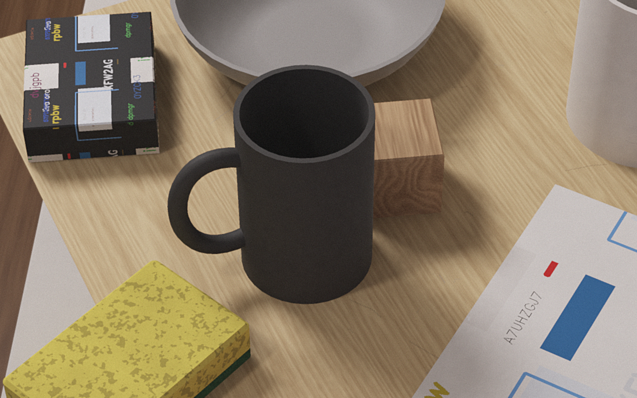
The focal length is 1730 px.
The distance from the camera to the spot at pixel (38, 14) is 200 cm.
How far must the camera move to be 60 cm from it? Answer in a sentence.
Going by the figure you gave, it's 140 cm.

